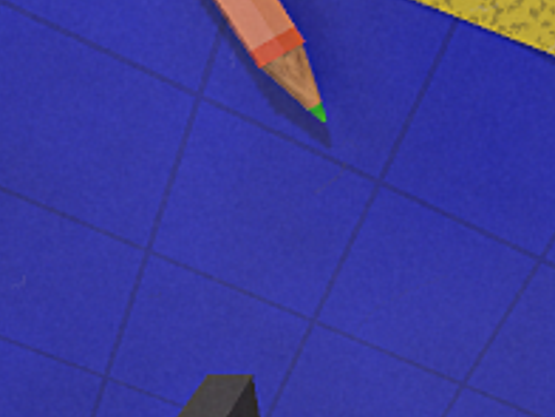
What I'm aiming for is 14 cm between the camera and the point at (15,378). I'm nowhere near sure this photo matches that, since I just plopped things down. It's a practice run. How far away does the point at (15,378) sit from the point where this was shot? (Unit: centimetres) 19.2
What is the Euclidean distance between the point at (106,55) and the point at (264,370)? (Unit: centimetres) 7.8
